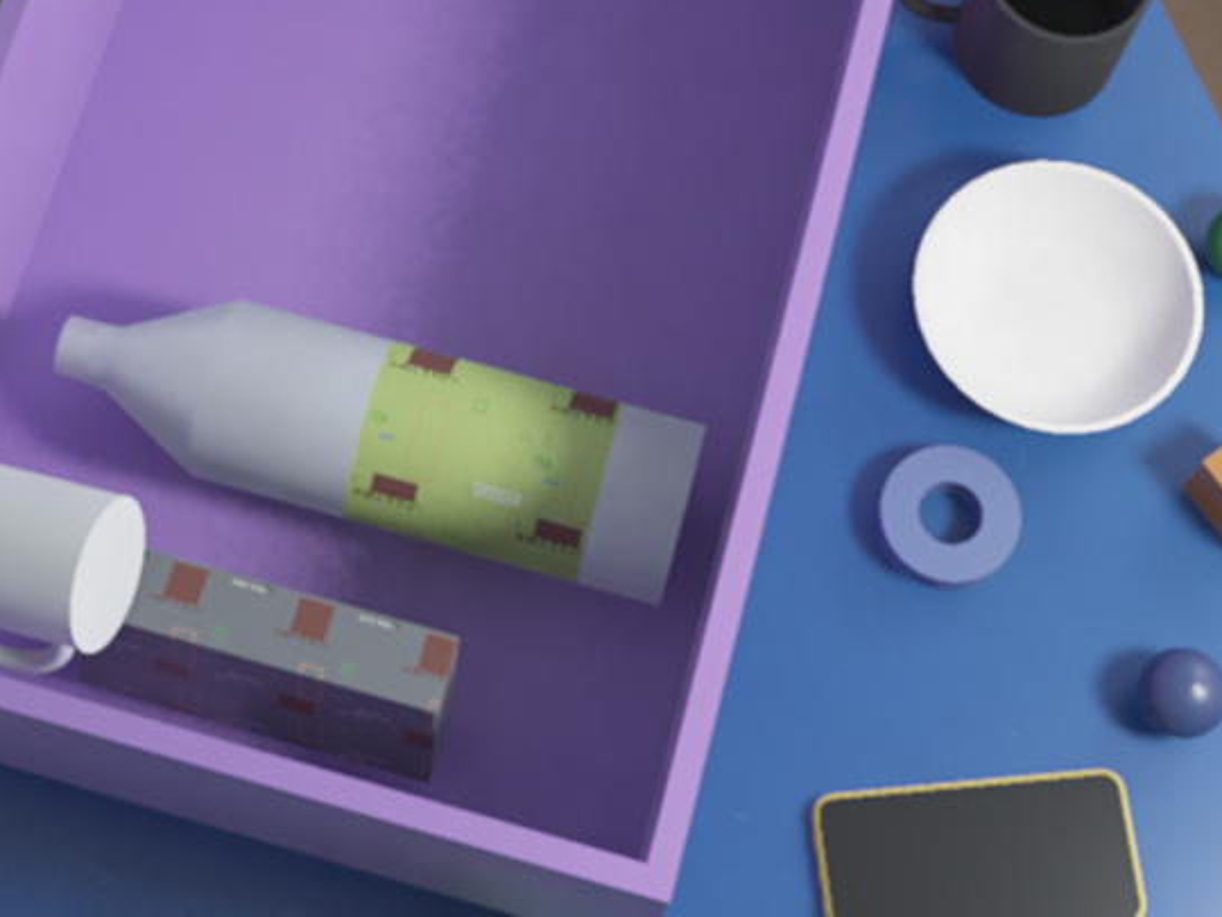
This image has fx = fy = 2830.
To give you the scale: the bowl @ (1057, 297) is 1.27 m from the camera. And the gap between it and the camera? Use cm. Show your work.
Depth = 127.0 cm (from the question)
Answer: 127.0 cm
